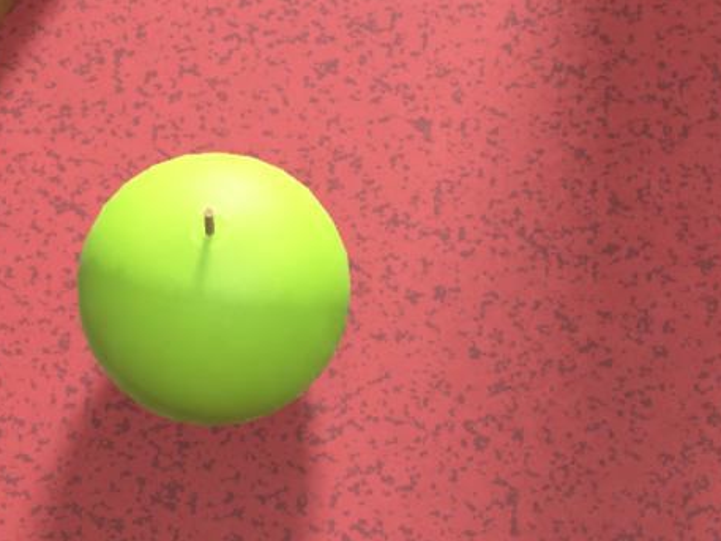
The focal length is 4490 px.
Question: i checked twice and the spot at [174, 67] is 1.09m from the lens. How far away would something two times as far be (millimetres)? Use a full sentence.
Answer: It works out to 2180 millimetres.

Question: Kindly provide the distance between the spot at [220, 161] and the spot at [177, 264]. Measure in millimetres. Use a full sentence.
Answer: The direct distance between the spot at [220, 161] and the spot at [177, 264] works out to 31 millimetres.

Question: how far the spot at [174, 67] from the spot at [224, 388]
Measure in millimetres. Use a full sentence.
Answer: Going straight from the spot at [174, 67] to the spot at [224, 388] covers 112 millimetres.

